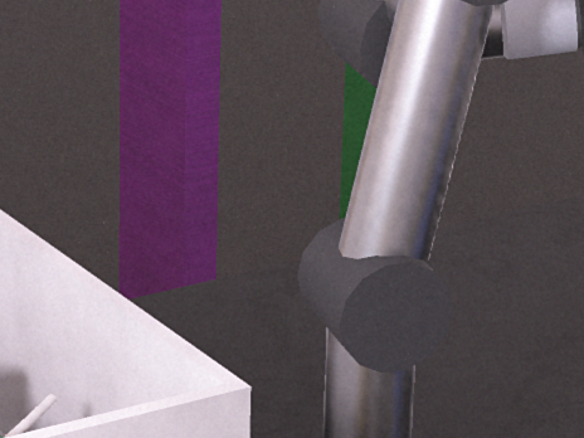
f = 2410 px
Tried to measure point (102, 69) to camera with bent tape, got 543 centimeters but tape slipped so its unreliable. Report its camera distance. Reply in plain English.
Along the camera's viewing axis, point (102, 69) is 536 centimeters out.

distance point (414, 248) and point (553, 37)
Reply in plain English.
The direct distance between point (414, 248) and point (553, 37) works out to 17 centimeters.

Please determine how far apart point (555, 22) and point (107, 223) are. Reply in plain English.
A string stretched from point (555, 22) to point (107, 223) would measure 296 centimeters.

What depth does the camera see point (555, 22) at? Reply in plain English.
The distance between the lens and point (555, 22) is 160 centimeters.

